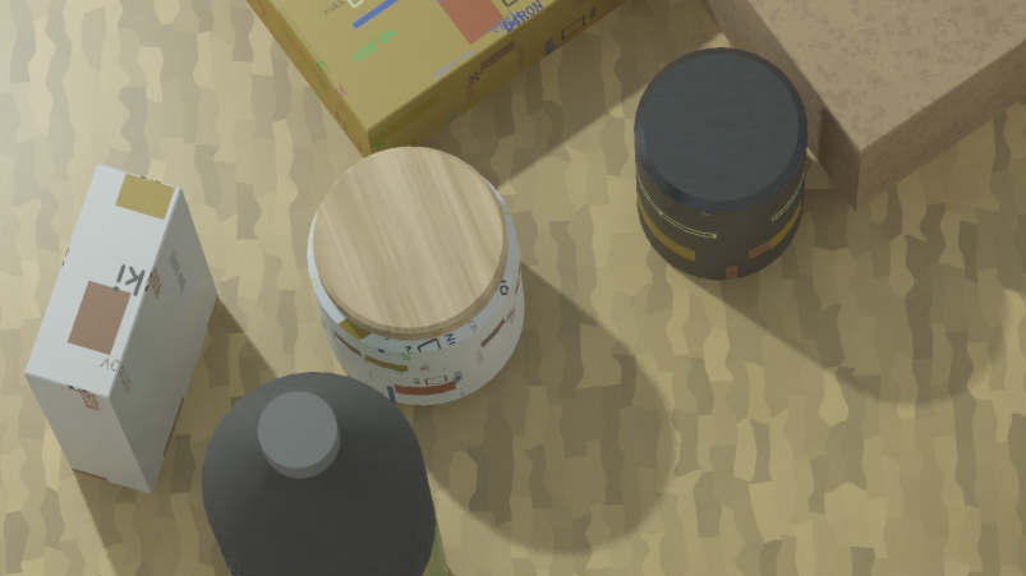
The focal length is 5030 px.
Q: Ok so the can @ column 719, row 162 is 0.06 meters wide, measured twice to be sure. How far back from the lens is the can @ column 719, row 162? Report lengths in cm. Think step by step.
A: Physical span ≈ 6.0 cm, as given
Edges: (635, 163), (805, 163)
Span in pixels = 805 - 635 = 170 px
Distance from the camera = focal length · physical span / span in pixels = 5030 · 6.0 / 170 = 177.5 cm
